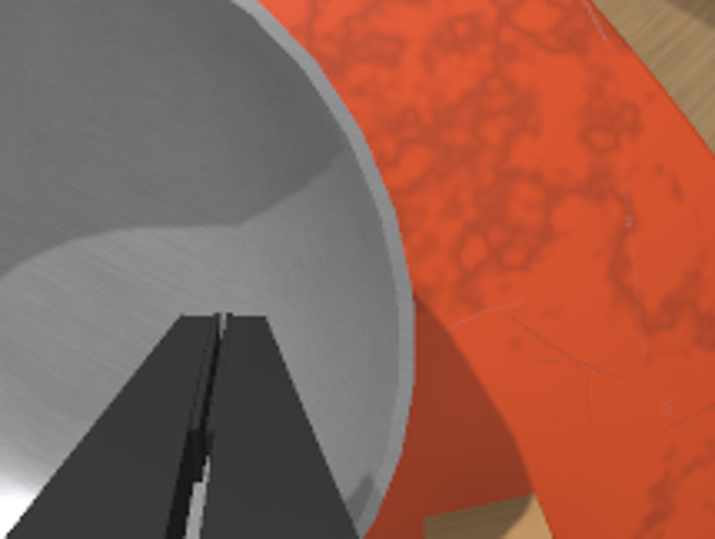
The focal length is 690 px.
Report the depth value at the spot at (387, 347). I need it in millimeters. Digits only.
152

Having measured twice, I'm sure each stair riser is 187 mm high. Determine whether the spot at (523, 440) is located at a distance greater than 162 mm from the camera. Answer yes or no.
yes

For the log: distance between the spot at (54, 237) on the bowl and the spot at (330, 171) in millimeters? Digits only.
95

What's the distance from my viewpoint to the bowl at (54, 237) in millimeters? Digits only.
196

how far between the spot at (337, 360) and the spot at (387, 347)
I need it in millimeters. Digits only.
25

